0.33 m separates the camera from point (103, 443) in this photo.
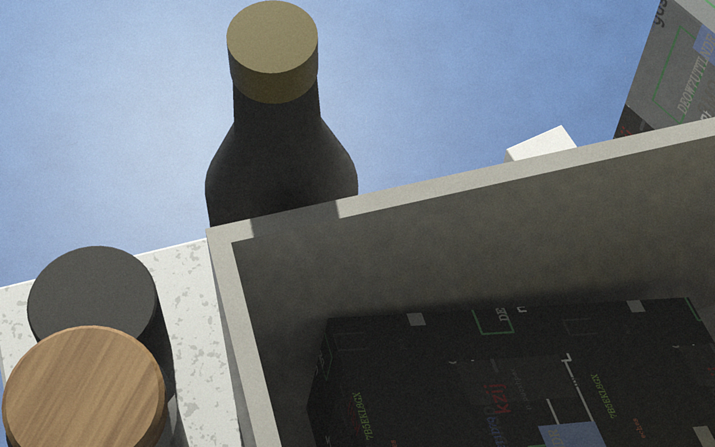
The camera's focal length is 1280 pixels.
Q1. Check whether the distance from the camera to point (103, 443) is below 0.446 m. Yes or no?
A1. yes

